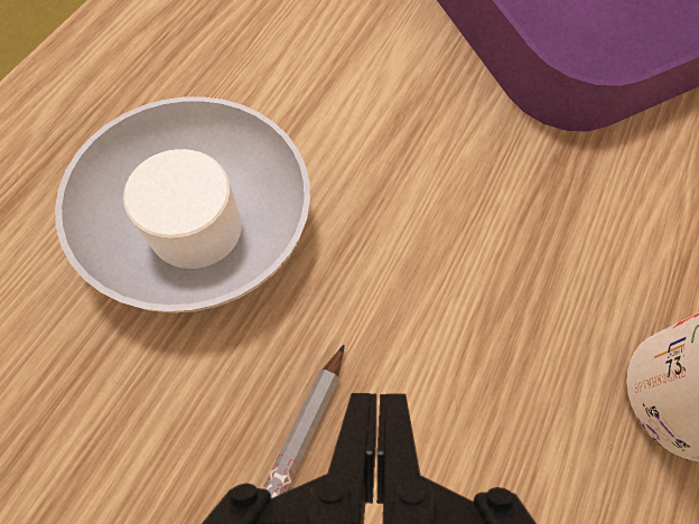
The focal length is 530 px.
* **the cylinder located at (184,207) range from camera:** 25.2 centimeters
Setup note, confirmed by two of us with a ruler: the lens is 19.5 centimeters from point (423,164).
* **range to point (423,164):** 19.5 centimeters
